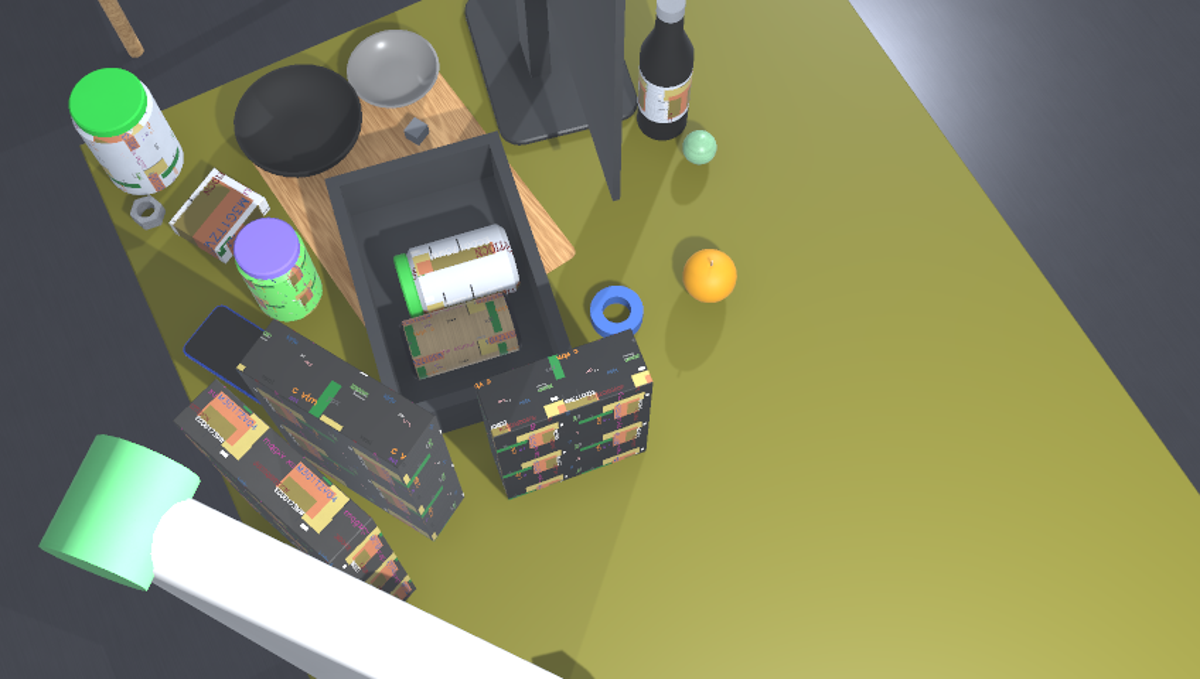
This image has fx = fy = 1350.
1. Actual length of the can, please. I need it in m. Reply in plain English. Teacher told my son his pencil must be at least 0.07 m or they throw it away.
Around 0.12 m long.
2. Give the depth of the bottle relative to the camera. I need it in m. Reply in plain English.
1.47 m or so.
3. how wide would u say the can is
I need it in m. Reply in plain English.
That'd be about 0.06 m.
